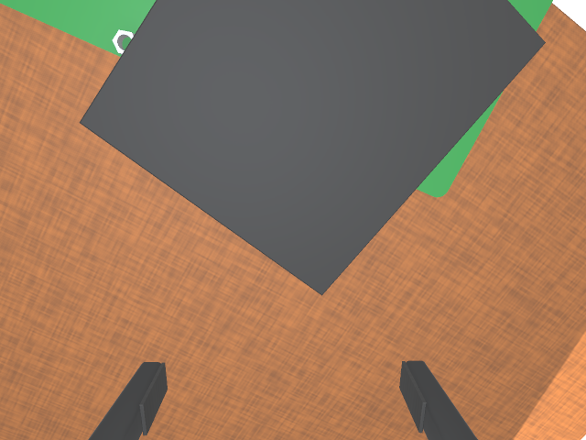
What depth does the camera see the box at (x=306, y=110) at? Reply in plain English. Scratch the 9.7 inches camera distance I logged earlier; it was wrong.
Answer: 6.2 inches, roughly.
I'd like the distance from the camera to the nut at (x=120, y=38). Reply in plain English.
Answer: Maybe 8.3 inches.
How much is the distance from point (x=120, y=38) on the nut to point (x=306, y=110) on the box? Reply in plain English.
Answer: Close to 5.4 inches.
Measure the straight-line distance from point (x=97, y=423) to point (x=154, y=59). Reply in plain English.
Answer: Roughly 11.9 inches.
